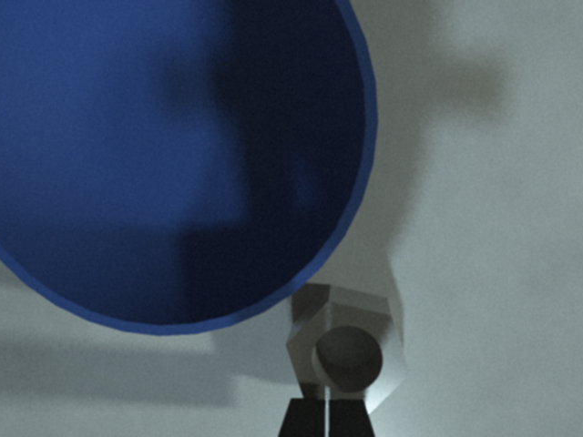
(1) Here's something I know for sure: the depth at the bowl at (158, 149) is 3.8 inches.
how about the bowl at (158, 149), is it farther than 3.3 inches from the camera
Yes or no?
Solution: yes
